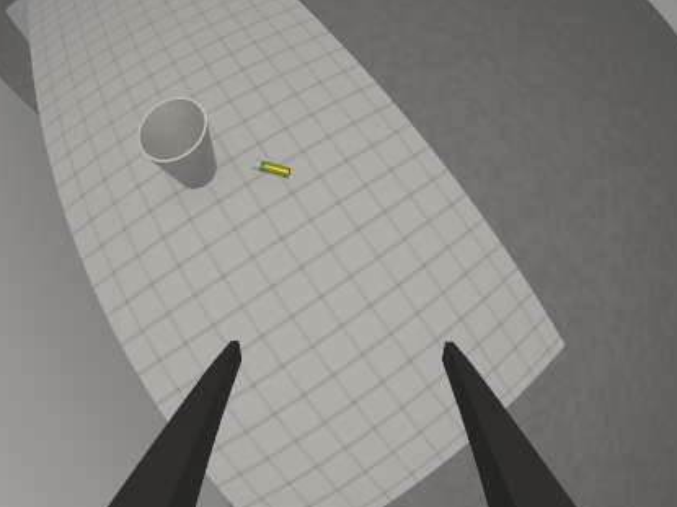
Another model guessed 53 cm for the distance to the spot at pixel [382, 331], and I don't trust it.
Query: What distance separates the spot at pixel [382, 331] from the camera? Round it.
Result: approximately 44 cm
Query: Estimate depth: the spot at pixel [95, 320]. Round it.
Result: approximately 71 cm
